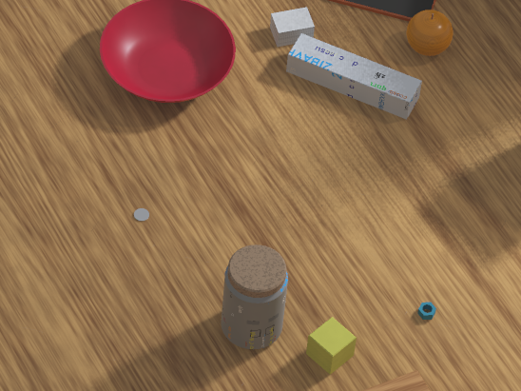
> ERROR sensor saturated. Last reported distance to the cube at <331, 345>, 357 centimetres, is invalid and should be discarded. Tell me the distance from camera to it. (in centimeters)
321
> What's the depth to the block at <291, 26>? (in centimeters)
354
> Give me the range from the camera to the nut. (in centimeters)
330
